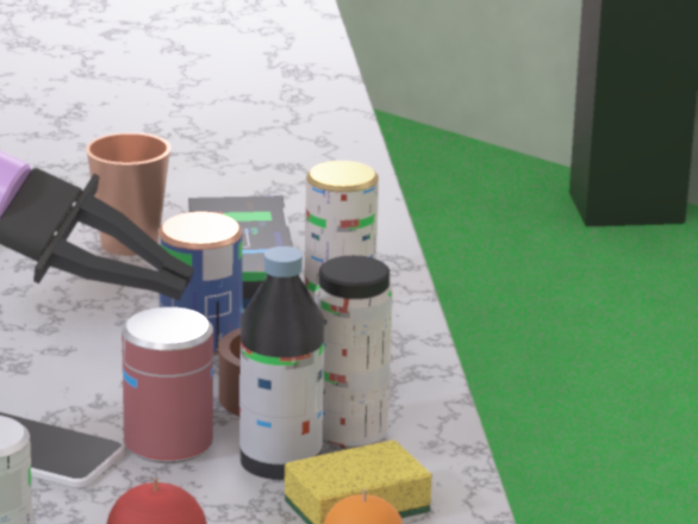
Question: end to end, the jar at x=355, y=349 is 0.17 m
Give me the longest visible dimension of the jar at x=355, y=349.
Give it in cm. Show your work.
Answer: Physical size ≈ 17.0 cm (as stated)
So the length is 17.0 cm.
